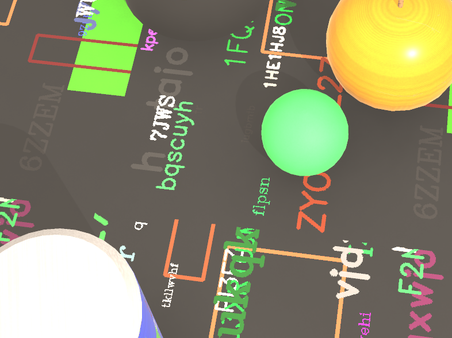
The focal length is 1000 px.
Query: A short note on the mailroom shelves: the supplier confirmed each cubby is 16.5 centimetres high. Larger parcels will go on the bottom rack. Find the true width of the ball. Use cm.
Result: approximately 4.2 centimetres
